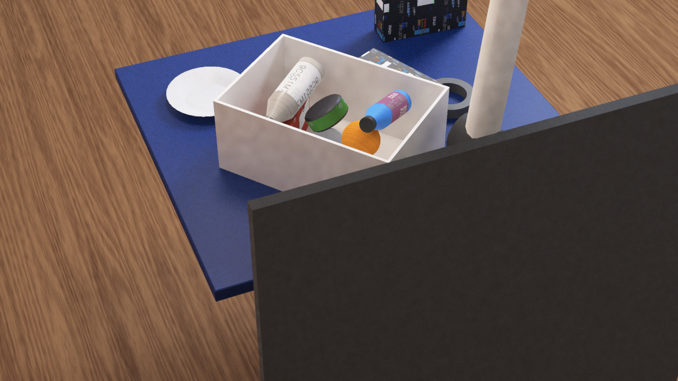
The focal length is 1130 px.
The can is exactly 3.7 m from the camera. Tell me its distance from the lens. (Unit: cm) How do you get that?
Depth ≈ 370.0 cm, as given
So the depth is 370.0 cm.
